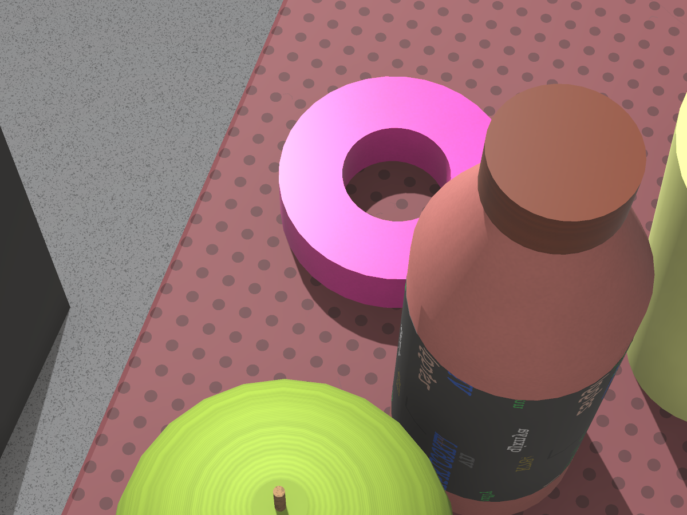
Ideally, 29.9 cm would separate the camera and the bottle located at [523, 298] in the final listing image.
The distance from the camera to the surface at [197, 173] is 128.1 cm.
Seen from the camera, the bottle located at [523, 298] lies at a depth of 26.8 cm.
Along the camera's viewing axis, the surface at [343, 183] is 39.7 cm out.
